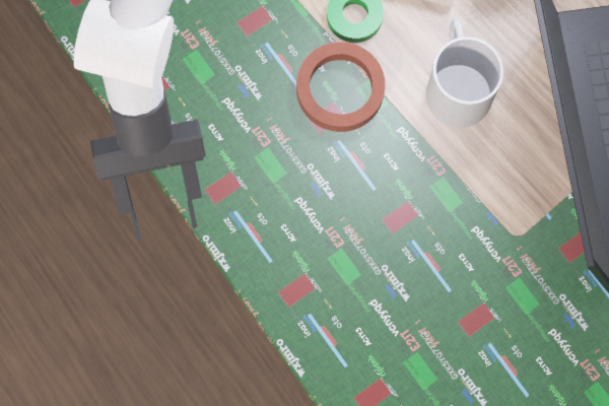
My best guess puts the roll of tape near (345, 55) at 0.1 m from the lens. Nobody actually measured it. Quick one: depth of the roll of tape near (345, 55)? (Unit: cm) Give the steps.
Real size ≈ 10.6 cm
Edges: (296, 86), (385, 86)
Size in the image = 385 − 296 = 89 px
Focal length ≈ 1650 px
Depth = focal length × real size ÷ size in the image = 1650 × 10.6 ÷ 89 = 196.5 cm
